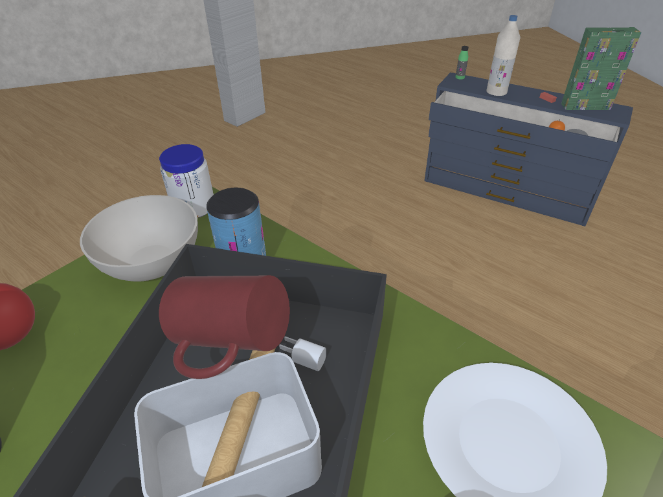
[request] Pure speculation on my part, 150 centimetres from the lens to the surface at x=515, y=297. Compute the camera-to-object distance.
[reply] about 191 centimetres
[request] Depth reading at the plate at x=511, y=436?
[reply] about 50.3 centimetres
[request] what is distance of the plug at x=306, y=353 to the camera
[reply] about 55.3 centimetres
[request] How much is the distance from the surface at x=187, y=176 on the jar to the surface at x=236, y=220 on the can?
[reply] about 18.1 centimetres
